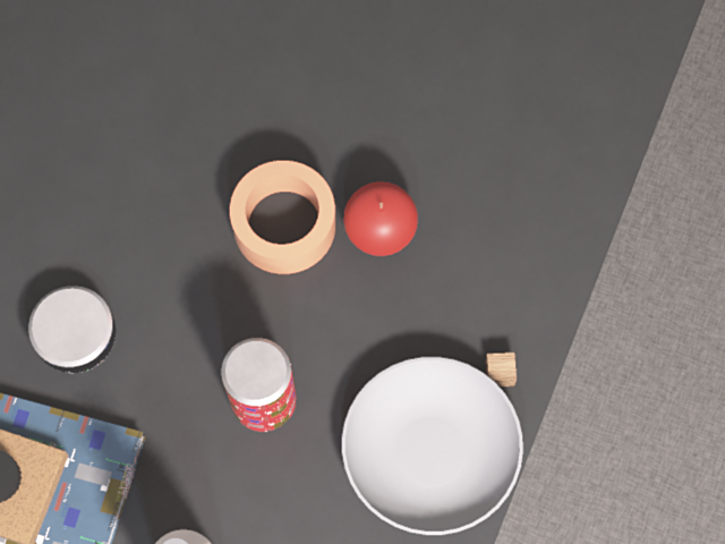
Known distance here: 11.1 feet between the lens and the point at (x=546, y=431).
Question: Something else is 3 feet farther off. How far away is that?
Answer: It works out to 14.1 feet.

